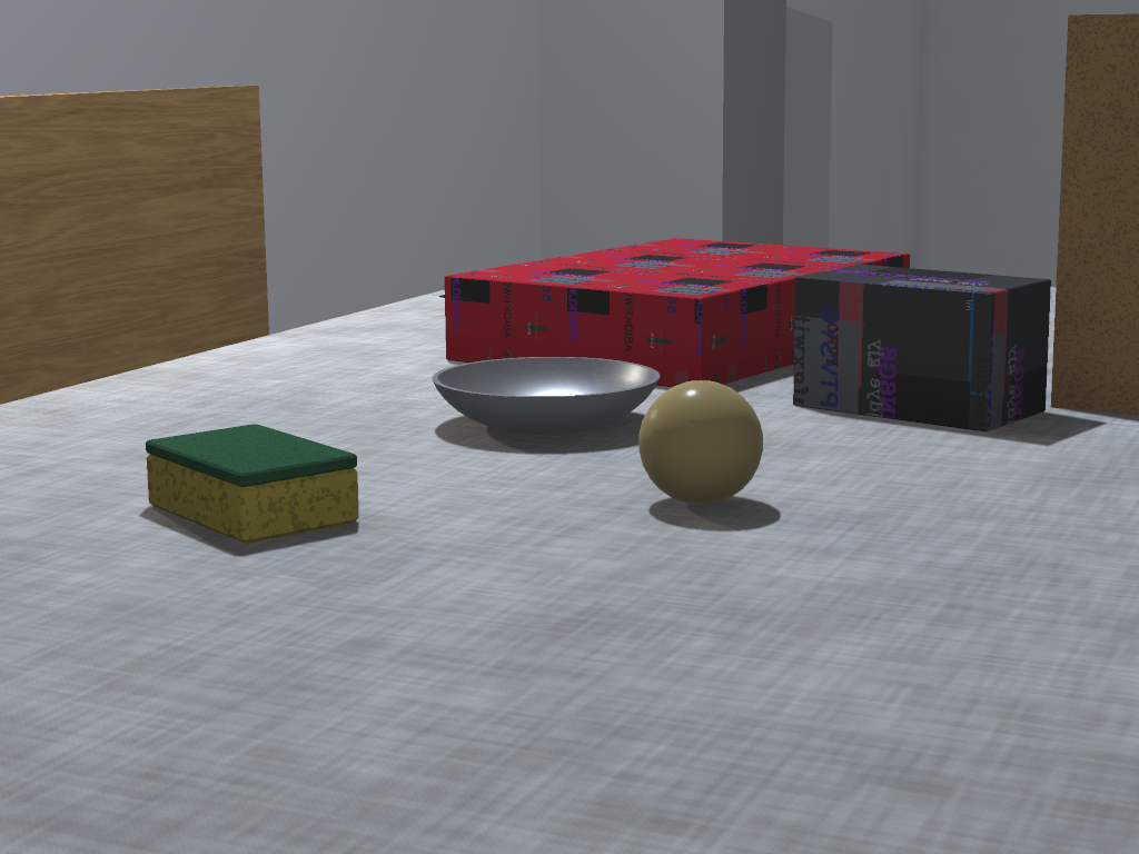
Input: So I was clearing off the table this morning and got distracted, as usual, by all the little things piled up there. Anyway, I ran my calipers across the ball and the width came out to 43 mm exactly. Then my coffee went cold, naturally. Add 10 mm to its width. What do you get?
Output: 53 mm
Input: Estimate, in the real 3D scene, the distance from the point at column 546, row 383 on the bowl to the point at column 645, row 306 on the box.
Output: 76 mm
